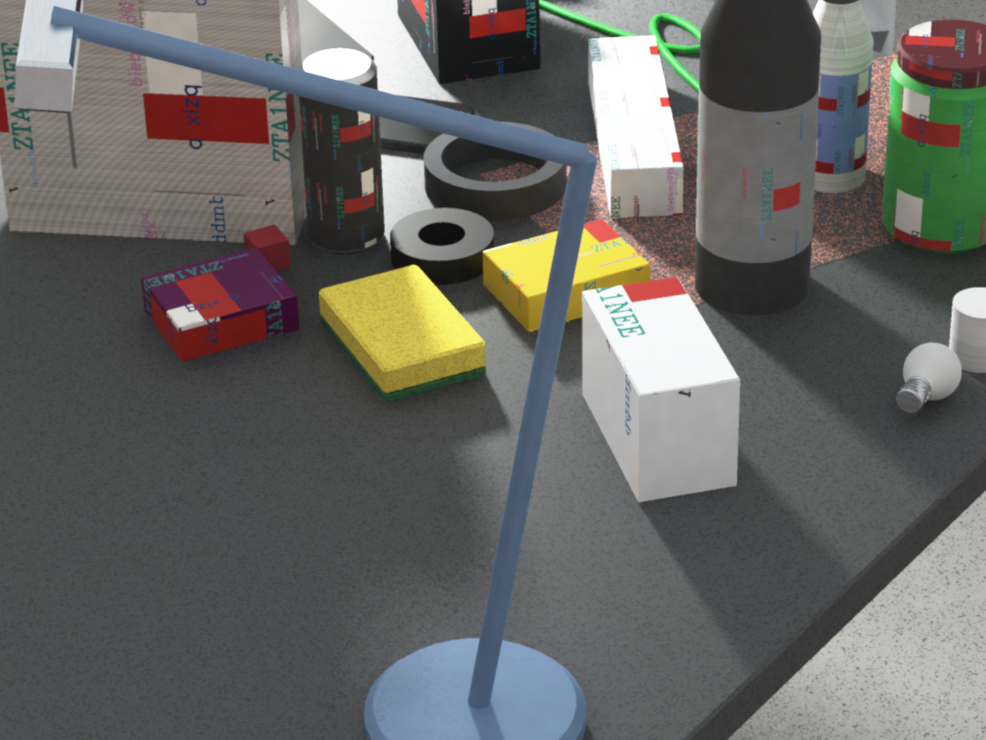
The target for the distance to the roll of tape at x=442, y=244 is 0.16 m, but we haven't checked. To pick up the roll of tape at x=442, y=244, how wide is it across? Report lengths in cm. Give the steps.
Distance from the camera ≈ 191.4 cm
Endpoints: (390, 246), (493, 246)
Span in pixels = 493 - 390 = 103 px
Focal length ≈ 2840 px
Physical span = distance from the camera × span in pixels / focal length = 191.4 × 103 / 2840 = 6.9 cm
